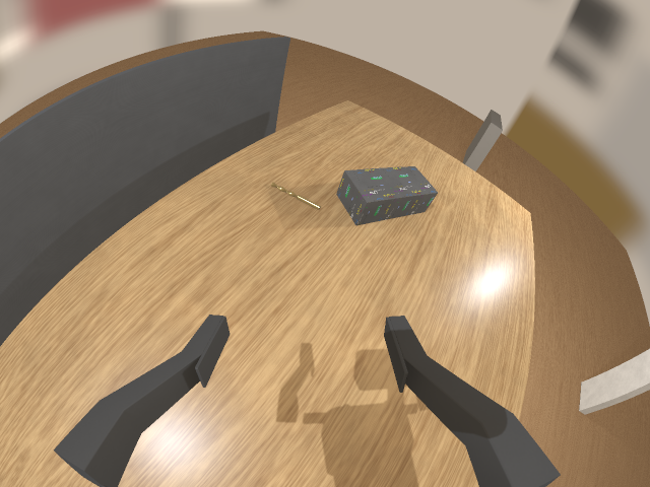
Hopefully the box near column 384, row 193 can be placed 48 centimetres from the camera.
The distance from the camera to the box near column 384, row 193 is 38 centimetres.
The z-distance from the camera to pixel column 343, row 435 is 22 centimetres.
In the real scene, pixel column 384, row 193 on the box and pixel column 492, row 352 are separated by 28 centimetres, point to point.
